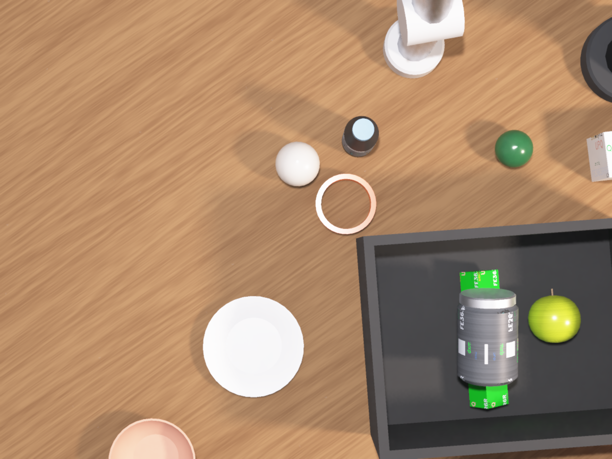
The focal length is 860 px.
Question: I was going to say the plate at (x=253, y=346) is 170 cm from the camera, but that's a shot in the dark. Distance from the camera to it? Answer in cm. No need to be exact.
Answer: about 131 cm

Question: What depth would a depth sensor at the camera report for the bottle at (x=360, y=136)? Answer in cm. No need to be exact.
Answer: about 120 cm

